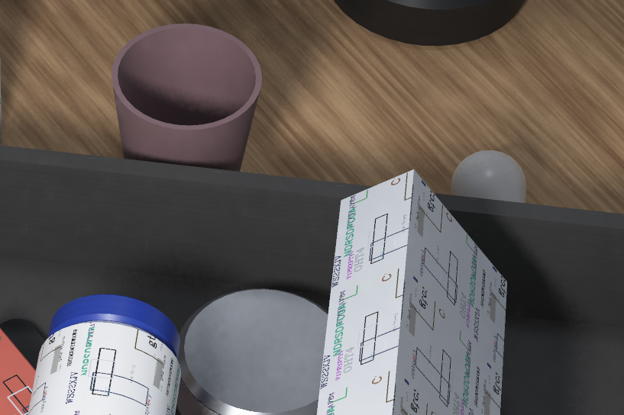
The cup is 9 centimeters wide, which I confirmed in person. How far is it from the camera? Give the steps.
True size = 9.0 cm, as given
Opposite edges: (113, 86), (256, 102)
Size in pixels = sqrt((256 - 113)^2 + (102 - 86)^2) = 144 px
Focal length ≈ 2930 px
Depth = focal length * true size / size in pixels = 2930 * 9.0 / 144 = 183.1 cm
